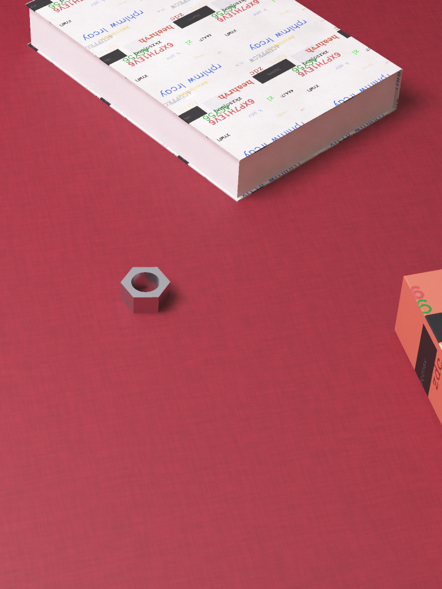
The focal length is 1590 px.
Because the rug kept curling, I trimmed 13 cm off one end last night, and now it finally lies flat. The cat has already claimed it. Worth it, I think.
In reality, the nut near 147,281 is 3 cm wide.
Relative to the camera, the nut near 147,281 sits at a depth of 96 cm.
